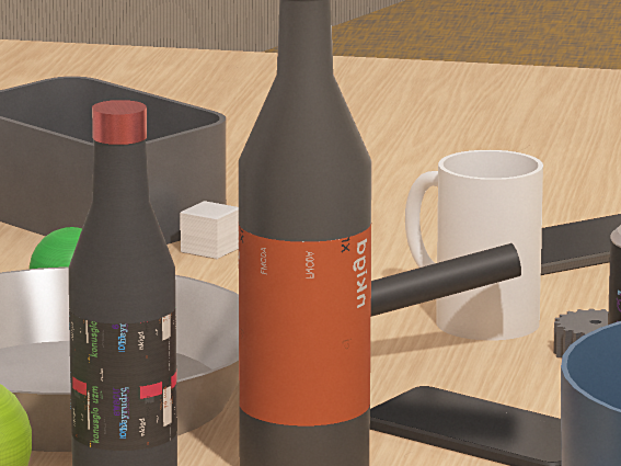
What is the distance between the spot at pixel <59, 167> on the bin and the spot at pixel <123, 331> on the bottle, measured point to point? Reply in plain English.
Approximately 1.7 ft.

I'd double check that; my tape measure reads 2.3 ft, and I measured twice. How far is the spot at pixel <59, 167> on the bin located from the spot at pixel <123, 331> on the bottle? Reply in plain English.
2.3 ft

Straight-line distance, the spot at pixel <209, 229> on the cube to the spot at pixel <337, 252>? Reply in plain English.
Straight line: 2 ft.

